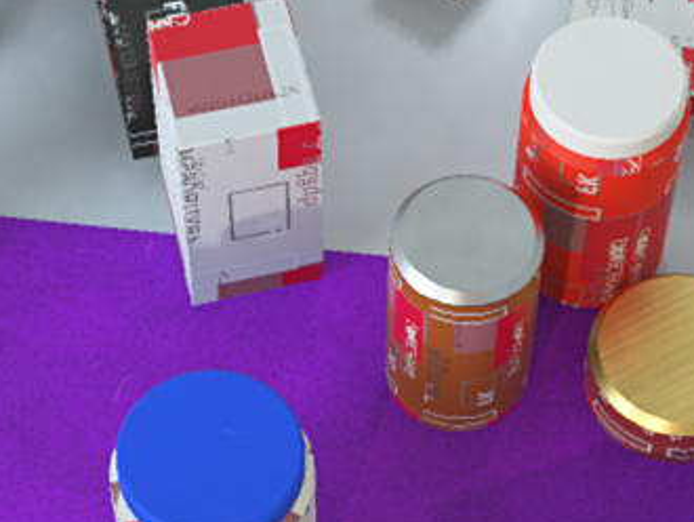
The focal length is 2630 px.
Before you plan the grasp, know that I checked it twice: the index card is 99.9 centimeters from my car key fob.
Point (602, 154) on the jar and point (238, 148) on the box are 15.7 centimeters apart.
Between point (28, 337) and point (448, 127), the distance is 23.3 centimeters.
